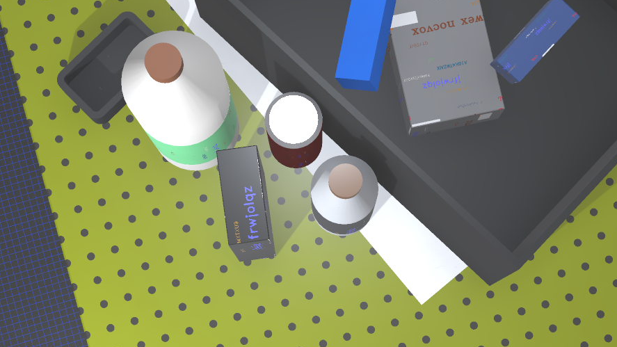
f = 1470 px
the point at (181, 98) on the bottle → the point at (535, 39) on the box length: 0.35 m
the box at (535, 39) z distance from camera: 1.36 m
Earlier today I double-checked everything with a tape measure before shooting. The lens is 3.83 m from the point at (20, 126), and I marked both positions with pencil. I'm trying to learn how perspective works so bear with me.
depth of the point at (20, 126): 3.83 m
